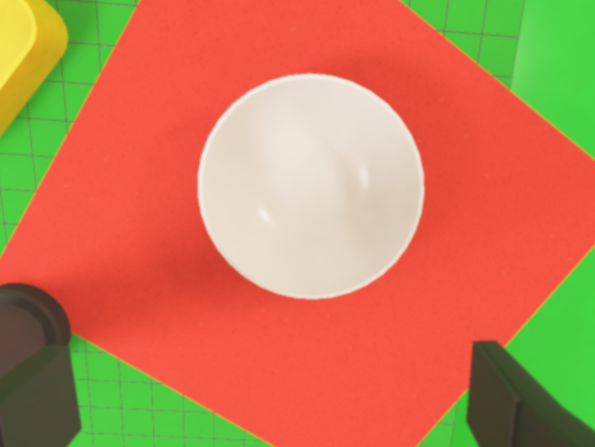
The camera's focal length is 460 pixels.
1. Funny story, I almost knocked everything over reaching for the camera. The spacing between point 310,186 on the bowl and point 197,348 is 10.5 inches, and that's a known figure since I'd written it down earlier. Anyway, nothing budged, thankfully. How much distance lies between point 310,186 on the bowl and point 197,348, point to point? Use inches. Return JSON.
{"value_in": 10.5}
